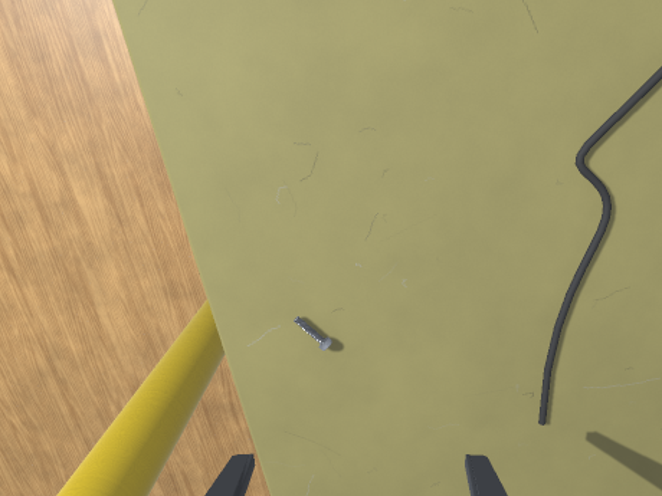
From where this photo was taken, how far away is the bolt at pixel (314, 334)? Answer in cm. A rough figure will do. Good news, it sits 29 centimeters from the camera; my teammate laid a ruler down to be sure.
29 centimeters
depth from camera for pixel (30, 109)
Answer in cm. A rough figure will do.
108 centimeters
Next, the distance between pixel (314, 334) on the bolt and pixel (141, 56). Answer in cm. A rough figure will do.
16 centimeters
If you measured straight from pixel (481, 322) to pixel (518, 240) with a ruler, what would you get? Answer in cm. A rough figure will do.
5 centimeters
